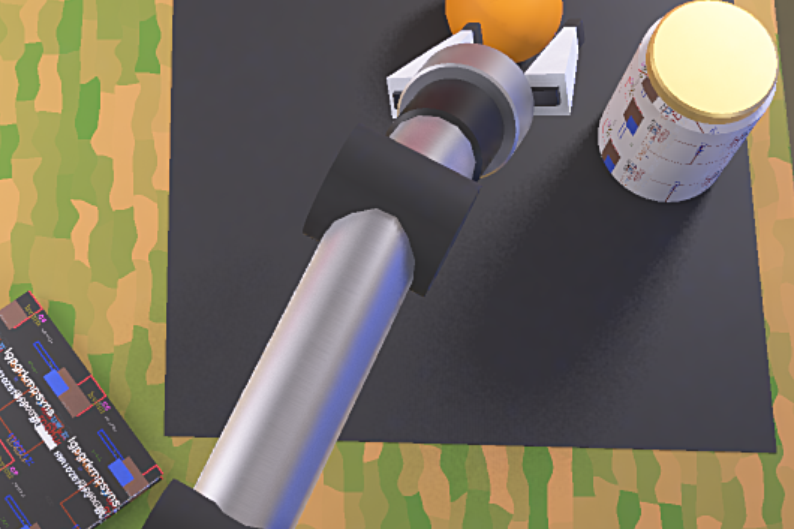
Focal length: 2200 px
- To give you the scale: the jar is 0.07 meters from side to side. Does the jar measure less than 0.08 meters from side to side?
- yes
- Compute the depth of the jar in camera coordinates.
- 1.14 meters
